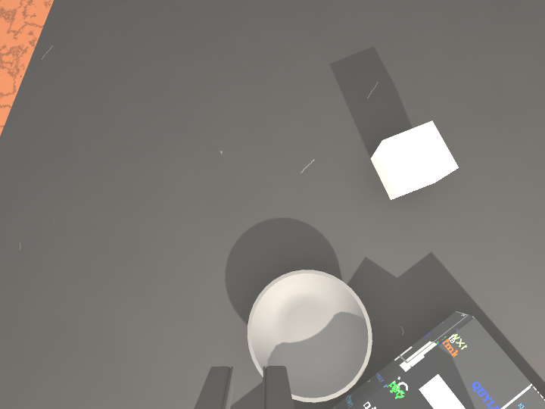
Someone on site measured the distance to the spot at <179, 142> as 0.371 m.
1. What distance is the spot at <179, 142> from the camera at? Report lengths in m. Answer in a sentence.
The distance between the lens and the spot at <179, 142> is 0.371 m.
